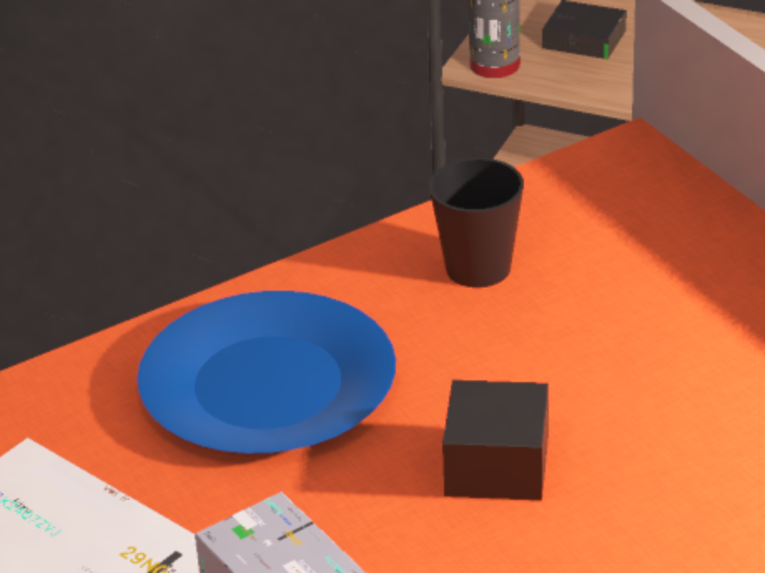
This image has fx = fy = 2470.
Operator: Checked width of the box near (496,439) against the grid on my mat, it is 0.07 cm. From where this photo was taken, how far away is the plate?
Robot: 1.9 m
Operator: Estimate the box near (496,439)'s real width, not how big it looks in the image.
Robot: Roughly 0.07 m. The 0.07 cm figure must have the wrong number or unit.
